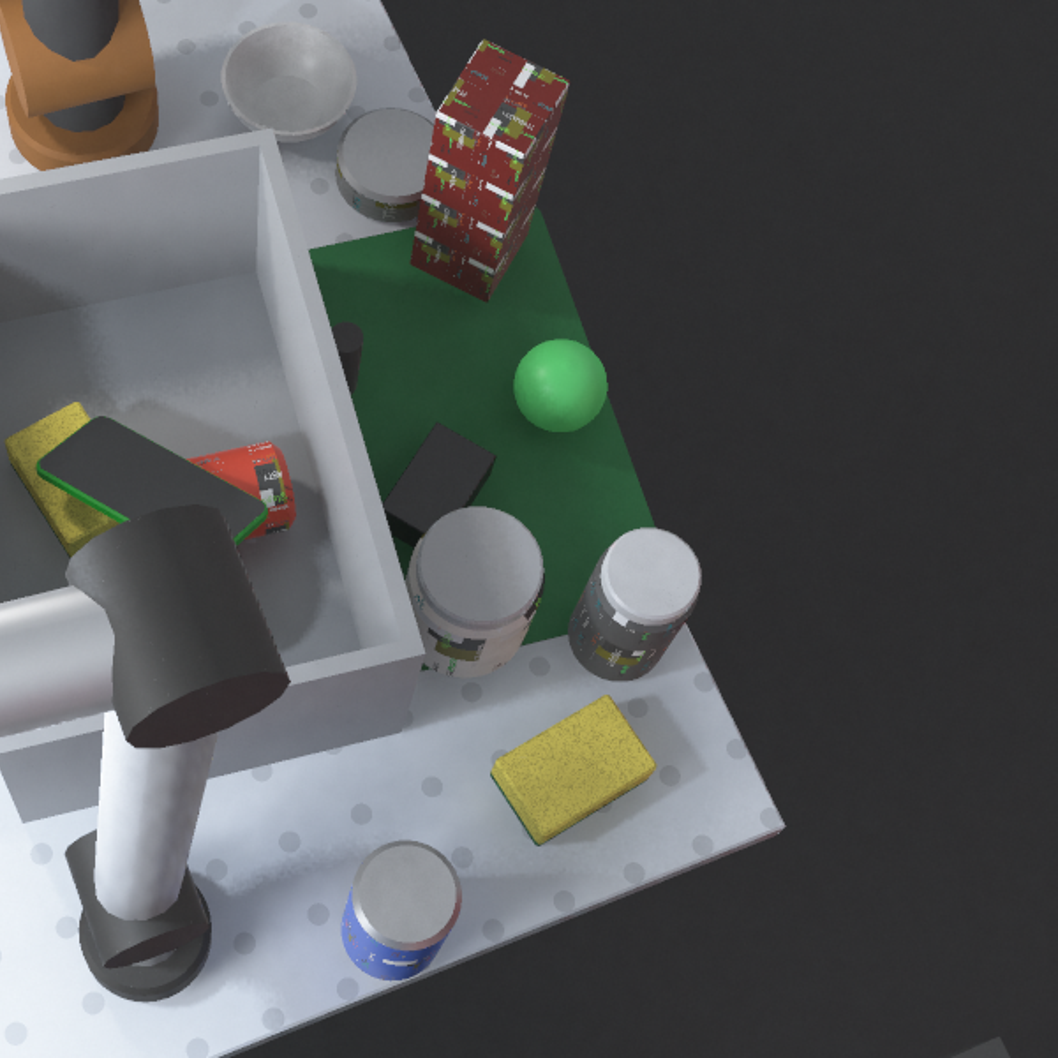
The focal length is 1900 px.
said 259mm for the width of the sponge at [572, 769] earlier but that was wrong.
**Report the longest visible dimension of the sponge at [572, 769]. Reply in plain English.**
96mm, roughly.

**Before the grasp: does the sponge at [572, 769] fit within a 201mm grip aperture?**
Yes

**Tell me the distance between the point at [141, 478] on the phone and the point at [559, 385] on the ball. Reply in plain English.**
That's roughly 299mm.

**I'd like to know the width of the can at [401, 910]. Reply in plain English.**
63mm wide.

